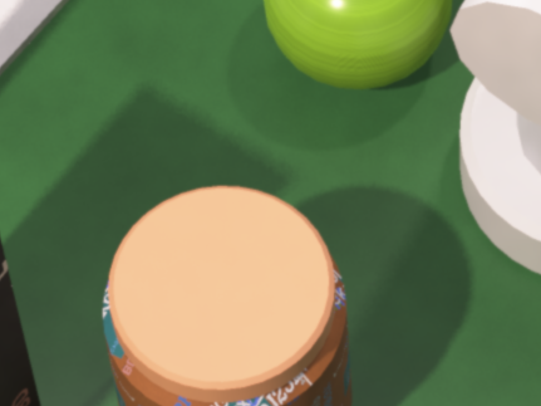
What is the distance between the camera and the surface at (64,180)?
1.44 m
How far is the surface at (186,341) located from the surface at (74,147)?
0.18 m
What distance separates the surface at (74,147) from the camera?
1.45 m
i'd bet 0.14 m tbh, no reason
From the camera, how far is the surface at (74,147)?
1.45 m
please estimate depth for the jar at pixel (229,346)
1.29 m
